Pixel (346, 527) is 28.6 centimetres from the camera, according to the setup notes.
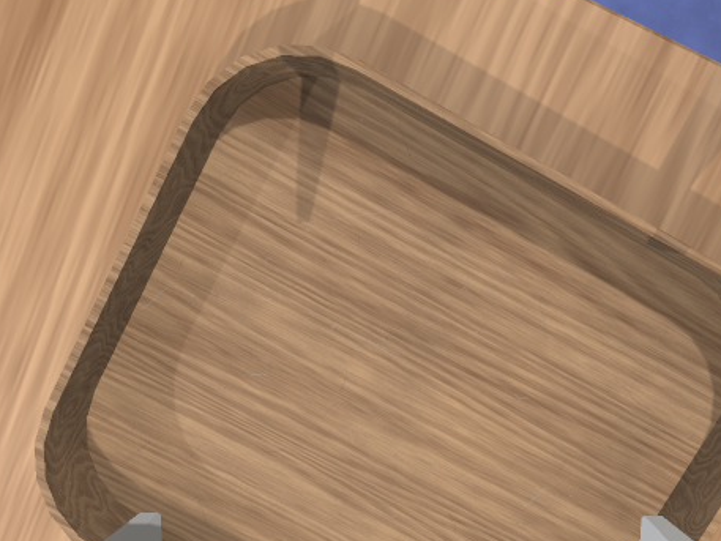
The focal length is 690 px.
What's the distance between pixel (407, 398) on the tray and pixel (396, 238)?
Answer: 6.5 centimetres
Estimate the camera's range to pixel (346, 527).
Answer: 28.6 centimetres
